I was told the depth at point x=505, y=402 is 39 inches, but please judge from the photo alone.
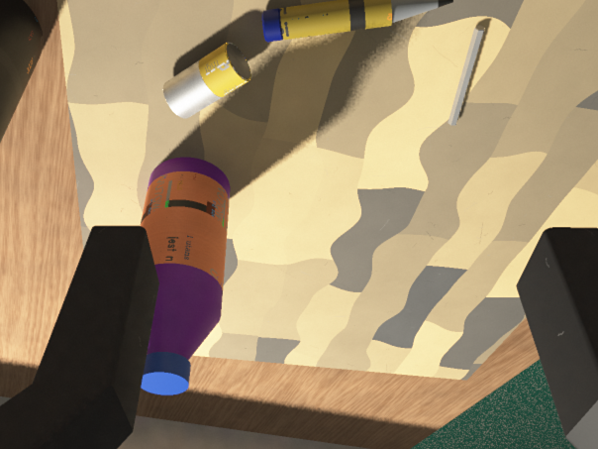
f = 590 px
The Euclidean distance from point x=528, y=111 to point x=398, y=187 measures 4.1 inches.
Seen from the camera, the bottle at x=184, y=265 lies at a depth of 14.4 inches.
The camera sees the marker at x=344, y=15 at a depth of 13 inches.
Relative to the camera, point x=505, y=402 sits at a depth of 106.3 inches.
